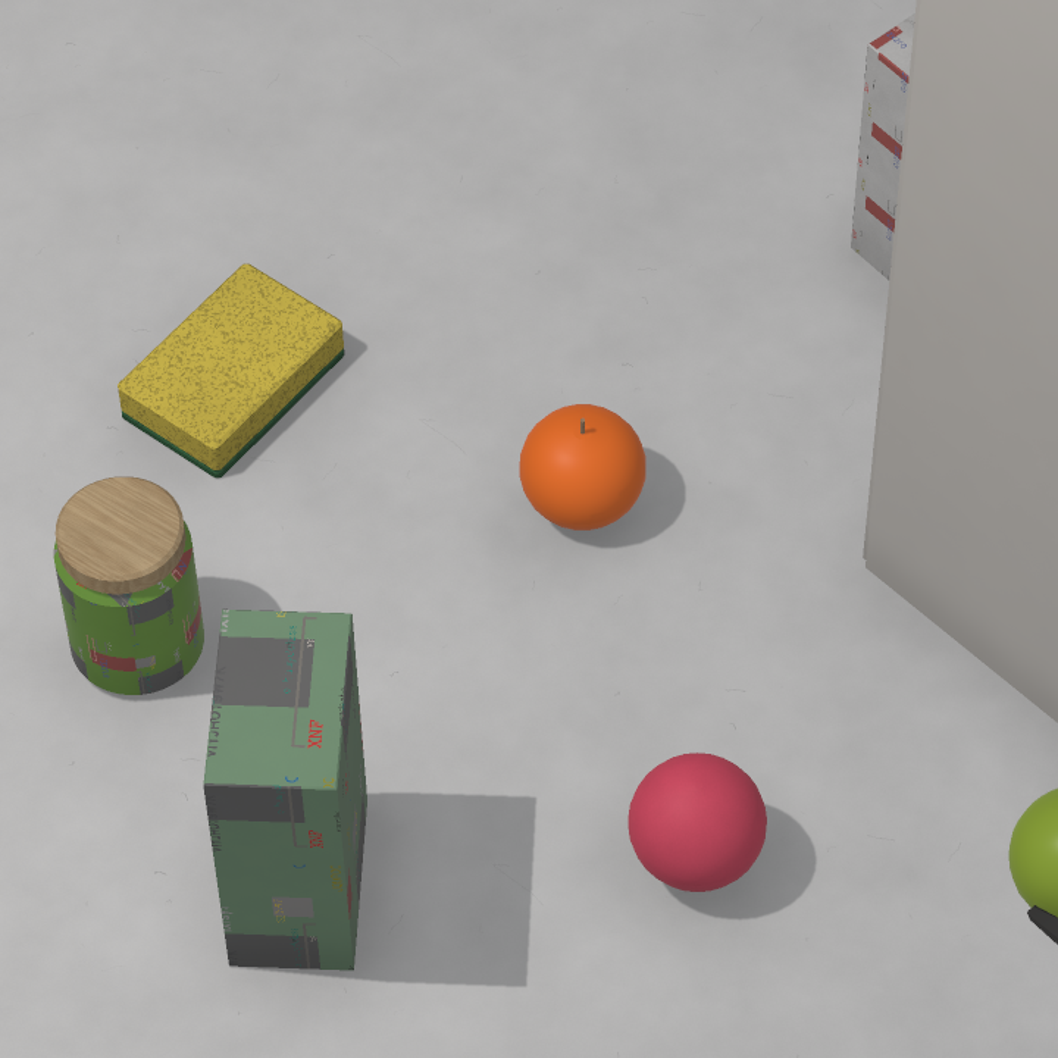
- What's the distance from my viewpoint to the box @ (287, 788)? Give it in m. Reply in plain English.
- The depth of the box @ (287, 788) is 1.83 m.
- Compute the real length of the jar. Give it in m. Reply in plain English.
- The longest visible dimension of the jar is 0.11 m.
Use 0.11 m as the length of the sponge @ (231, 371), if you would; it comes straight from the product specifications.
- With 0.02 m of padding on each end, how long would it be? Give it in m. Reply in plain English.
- That would be 0.15 m.
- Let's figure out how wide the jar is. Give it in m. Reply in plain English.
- The span of the jar from edge to edge is 0.07 m.
